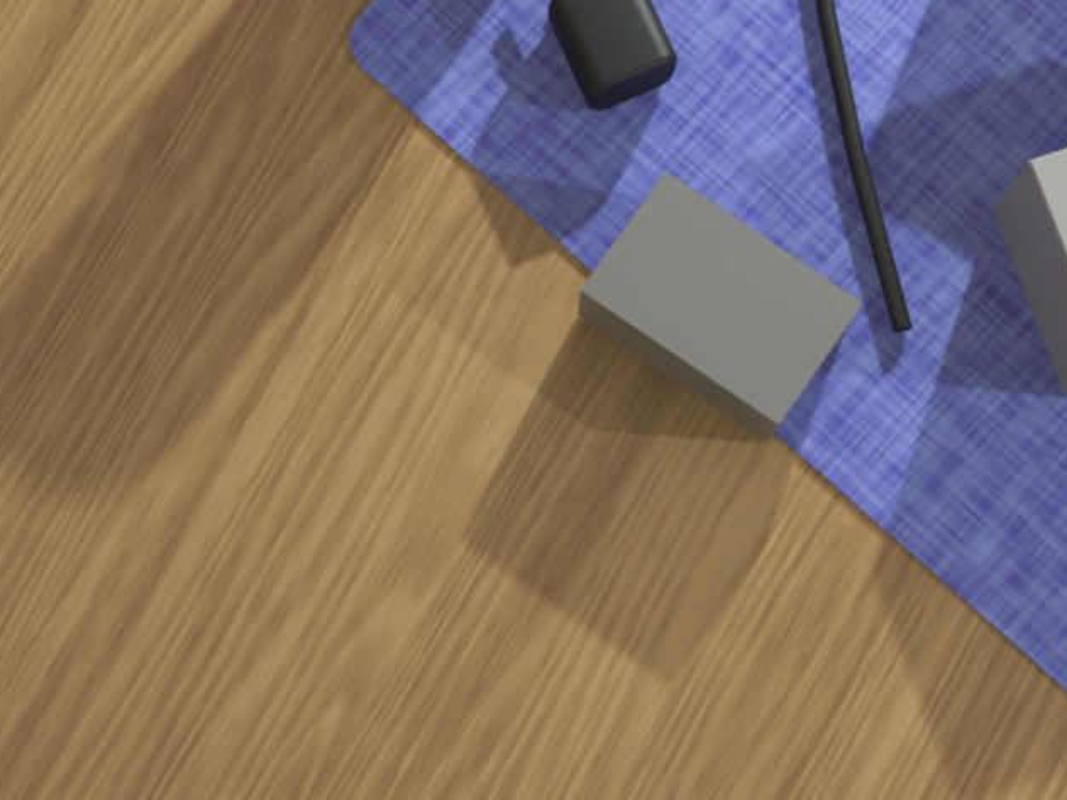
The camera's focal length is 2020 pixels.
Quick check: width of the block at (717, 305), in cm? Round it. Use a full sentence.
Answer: The span of the block at (717, 305) from edge to edge is 6 cm.
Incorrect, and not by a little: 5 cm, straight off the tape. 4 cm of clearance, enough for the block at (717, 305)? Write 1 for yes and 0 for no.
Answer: 0
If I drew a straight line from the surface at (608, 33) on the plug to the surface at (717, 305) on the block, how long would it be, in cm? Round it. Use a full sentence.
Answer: Going straight from the surface at (608, 33) on the plug to the surface at (717, 305) on the block covers 9 cm.
